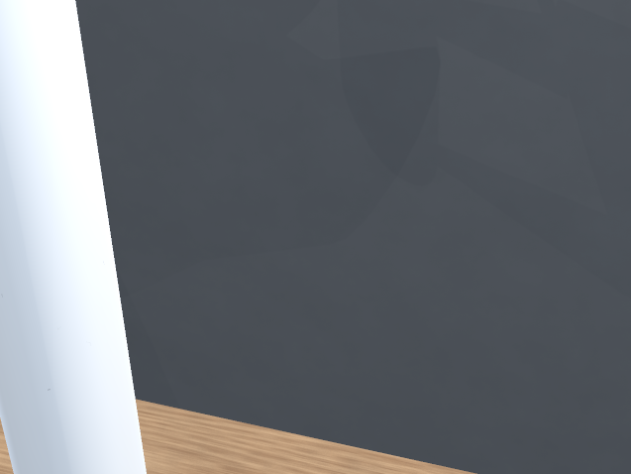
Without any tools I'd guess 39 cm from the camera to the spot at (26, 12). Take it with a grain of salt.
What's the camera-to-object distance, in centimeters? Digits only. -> 38.1
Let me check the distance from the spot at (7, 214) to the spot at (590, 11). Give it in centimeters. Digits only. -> 60.6
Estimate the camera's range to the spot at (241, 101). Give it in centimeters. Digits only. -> 106.8
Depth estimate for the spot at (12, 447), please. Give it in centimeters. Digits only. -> 49.8
